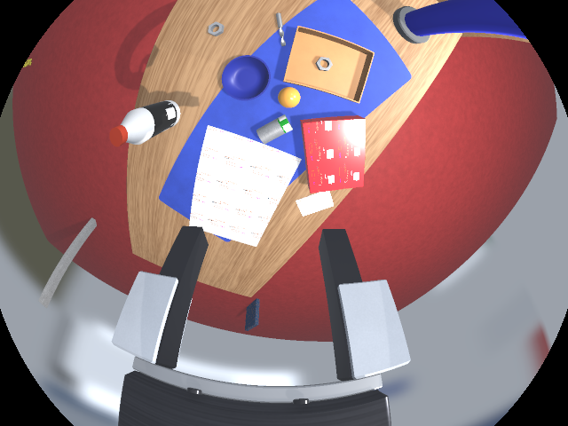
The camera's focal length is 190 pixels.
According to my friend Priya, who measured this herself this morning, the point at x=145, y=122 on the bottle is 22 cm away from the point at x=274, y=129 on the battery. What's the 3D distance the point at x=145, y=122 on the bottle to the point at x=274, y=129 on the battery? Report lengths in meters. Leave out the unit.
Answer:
0.22
